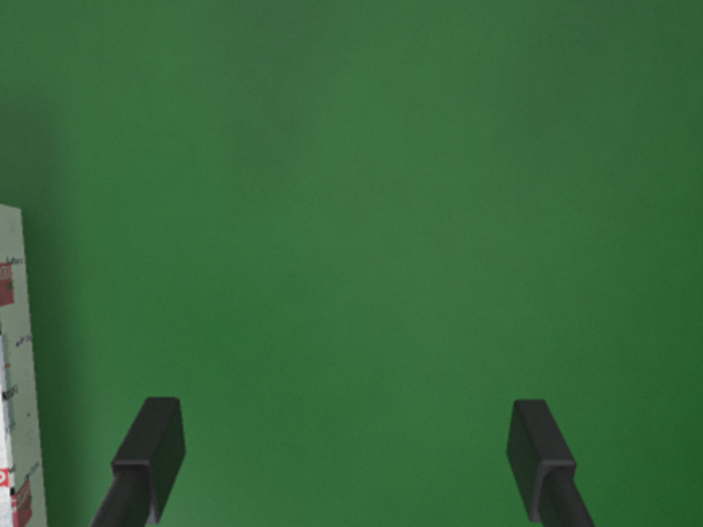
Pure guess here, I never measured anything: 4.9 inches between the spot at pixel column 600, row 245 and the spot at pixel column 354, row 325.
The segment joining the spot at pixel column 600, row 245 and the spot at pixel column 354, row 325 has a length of 3.6 inches.
